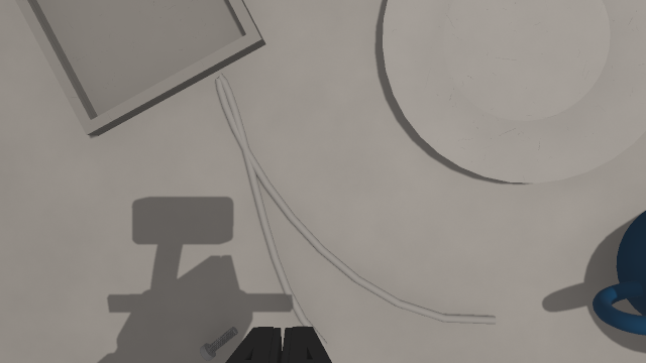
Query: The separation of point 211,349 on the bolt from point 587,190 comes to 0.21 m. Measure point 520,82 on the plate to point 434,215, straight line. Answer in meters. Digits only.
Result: 0.079
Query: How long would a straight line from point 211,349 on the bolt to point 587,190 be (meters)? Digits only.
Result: 0.21
